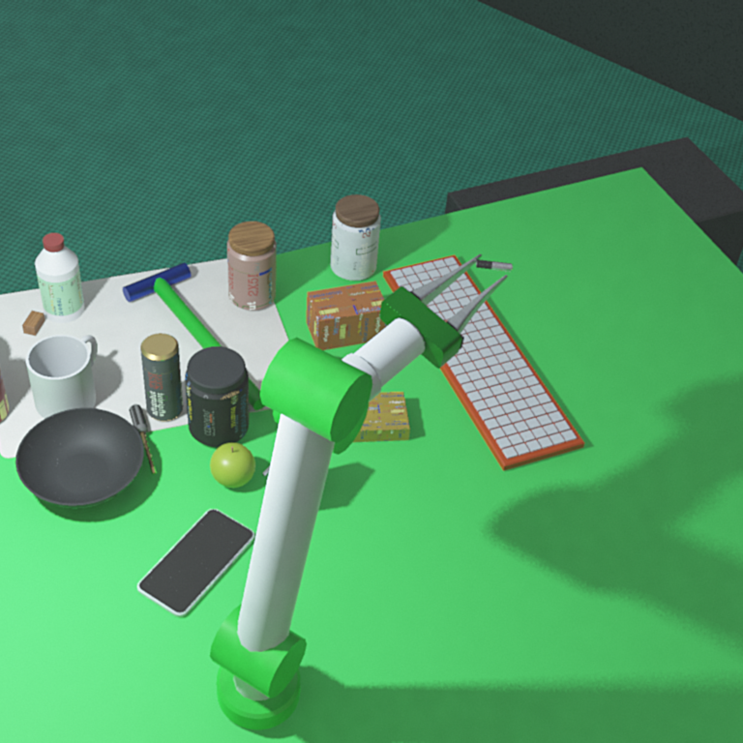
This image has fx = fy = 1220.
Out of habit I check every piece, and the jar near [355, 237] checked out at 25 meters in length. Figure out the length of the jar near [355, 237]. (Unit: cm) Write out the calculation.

25 meters can't be right, so I'll go by the picture.
Distance from the camera ≈ 195.1 cm
Edges: (353, 280), (358, 195)
Apparent size = sqrt((358 - 353)^2 + (280 - 195)^2) = 85 px
True size = distance from the camera * apparent size / focal length = 195.1 * 85 / 1220 = 13.6 cm
